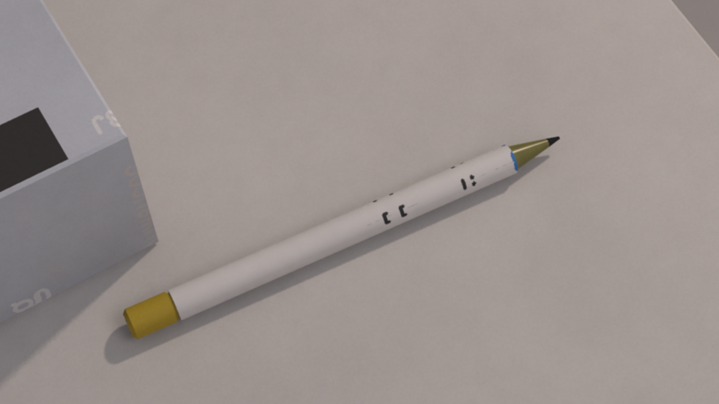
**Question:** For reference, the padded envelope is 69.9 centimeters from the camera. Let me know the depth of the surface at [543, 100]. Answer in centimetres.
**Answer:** 36.5 cm

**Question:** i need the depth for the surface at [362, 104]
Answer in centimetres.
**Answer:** 36.4 cm

